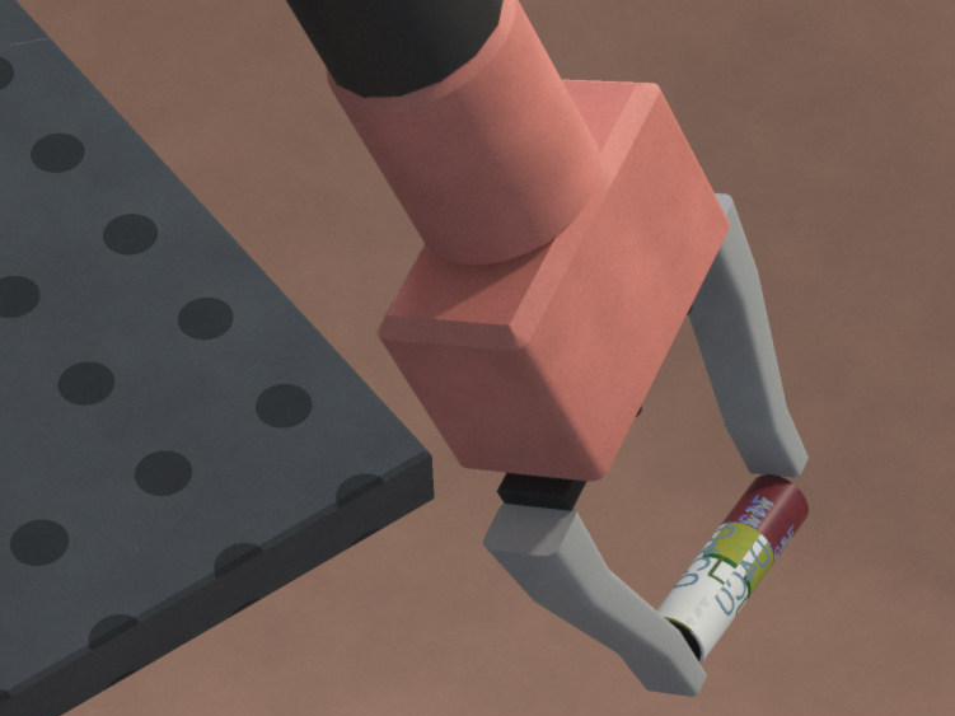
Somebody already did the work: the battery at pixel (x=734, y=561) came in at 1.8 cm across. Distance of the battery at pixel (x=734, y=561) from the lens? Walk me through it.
Actual size ≈ 1.8 cm (from the question)
Opposite edges: (707, 544), (759, 583)
Size in the image = sqrt((759 - 707)^2 + (583 - 544)^2) = 65 px
Focal length ≈ 3730 px
Distance from the camera = focal length * actual size / size in the image = 3730 * 1.8 / 65 = 103.3 cm
